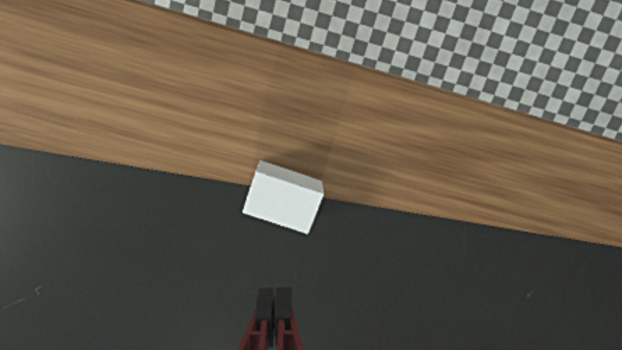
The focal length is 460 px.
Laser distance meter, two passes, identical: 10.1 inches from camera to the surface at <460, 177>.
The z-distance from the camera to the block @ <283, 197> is 9.2 inches.
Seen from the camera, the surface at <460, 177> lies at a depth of 10.1 inches.
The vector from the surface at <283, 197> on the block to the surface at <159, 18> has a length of 4.2 inches.
